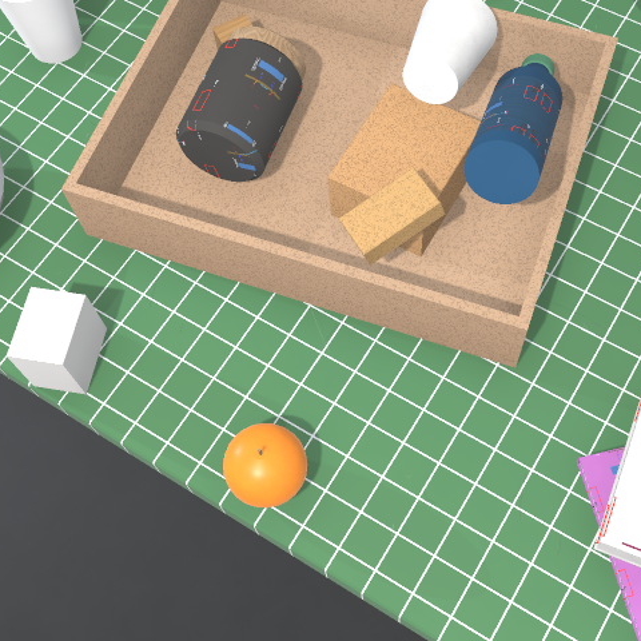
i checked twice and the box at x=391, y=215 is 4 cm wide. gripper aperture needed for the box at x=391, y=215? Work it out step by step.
Actual size ~ 4.0 cm (given)
There's nothing to calculate: the width is 4.0 cm.
